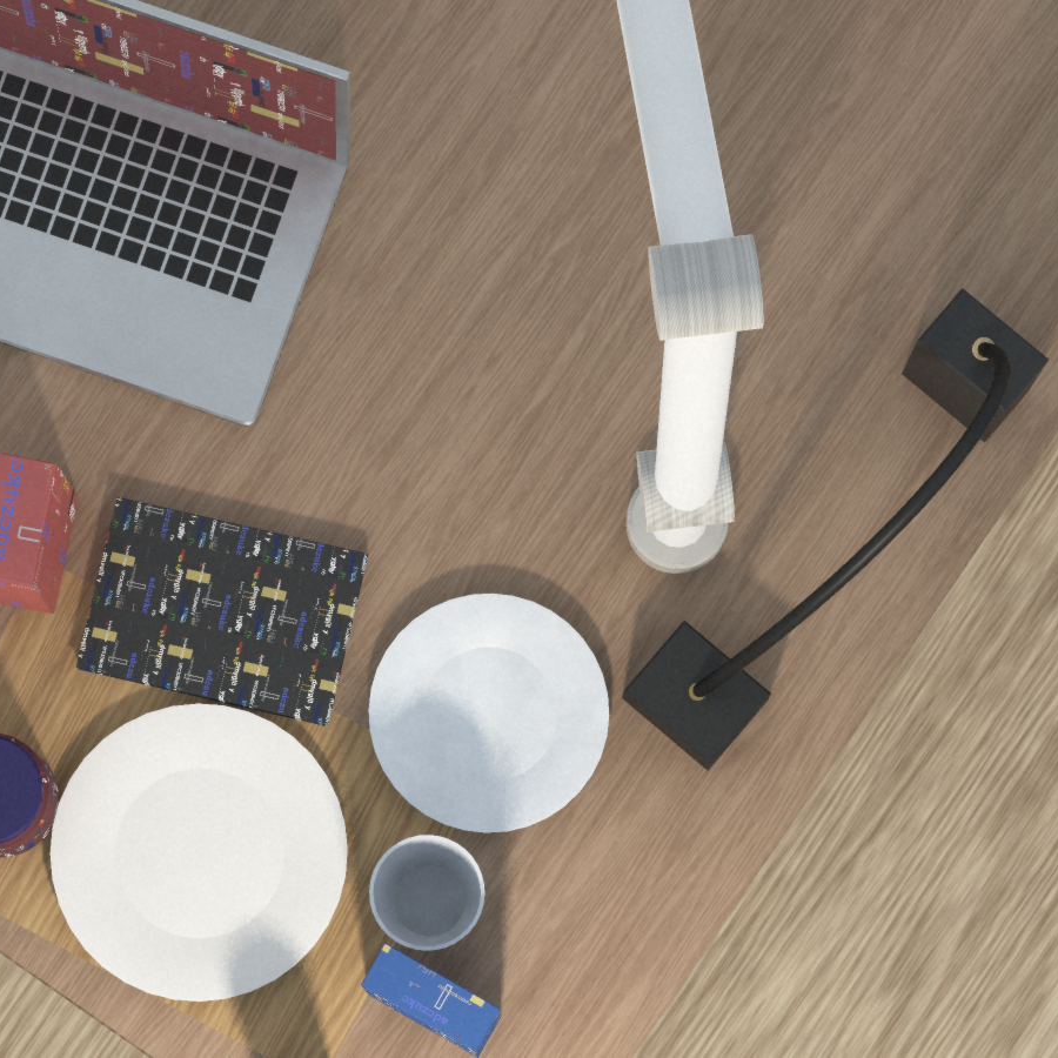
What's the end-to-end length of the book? 0.2 metres
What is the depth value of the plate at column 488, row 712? 3.59 metres
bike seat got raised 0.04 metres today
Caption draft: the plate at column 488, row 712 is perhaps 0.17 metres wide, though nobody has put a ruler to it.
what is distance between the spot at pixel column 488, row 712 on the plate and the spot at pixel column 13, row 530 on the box 0.41 metres
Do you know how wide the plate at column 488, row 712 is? 0.18 metres
